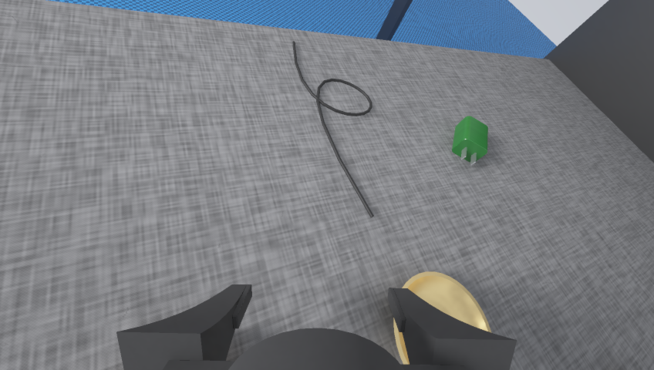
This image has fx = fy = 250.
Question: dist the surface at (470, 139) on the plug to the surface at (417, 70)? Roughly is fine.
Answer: The Euclidean distance from the surface at (470, 139) on the plug to the surface at (417, 70) measures 15 centimeters.

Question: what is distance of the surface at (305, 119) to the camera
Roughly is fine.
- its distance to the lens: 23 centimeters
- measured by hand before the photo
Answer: The surface at (305, 119) sits 23 centimeters from the camera.

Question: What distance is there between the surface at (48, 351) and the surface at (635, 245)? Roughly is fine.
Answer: In the real scene, the surface at (48, 351) and the surface at (635, 245) are separated by 52 centimeters, point to point.

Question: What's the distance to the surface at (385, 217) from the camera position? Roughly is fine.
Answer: Seen from the camera, the surface at (385, 217) lies at a depth of 20 centimeters.

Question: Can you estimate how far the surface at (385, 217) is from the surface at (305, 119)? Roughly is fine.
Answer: The segment joining the surface at (305, 119) and the surface at (385, 217) has a length of 11 centimeters.

